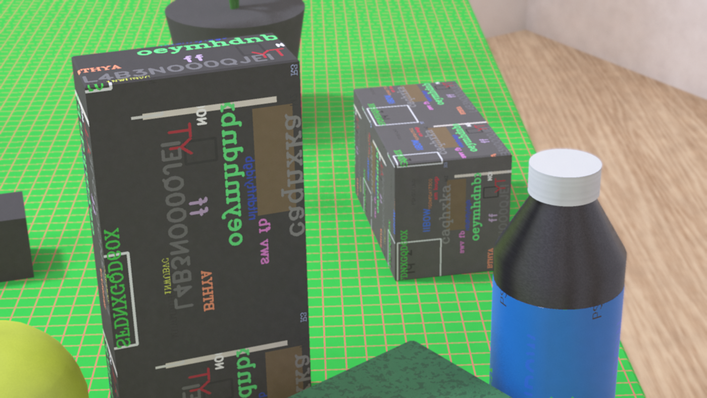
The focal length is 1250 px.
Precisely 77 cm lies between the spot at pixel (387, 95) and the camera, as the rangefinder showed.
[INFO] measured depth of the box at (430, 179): 68.2 cm.
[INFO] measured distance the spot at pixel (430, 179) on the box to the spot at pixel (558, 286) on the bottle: 18.1 cm.
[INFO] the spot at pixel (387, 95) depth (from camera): 77 cm.
